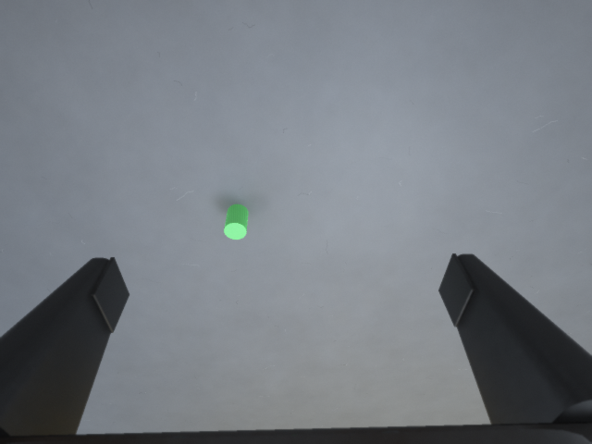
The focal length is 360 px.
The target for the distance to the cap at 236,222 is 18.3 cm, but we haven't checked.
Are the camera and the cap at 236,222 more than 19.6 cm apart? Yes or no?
Yes
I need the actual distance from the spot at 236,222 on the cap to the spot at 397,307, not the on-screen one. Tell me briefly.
The distance is about 19.1 cm.
